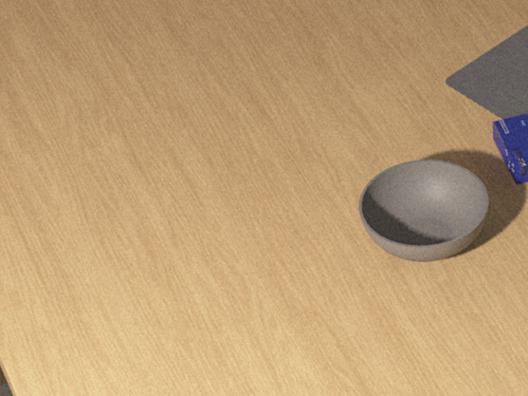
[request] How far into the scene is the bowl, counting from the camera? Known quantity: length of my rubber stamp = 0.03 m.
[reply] about 2.64 m
